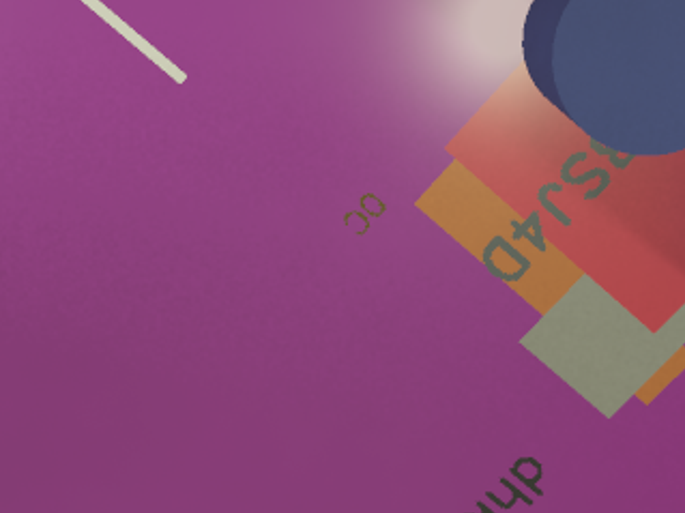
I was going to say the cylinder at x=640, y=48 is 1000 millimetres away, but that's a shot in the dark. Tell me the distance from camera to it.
187 millimetres
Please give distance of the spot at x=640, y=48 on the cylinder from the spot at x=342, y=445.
138 millimetres
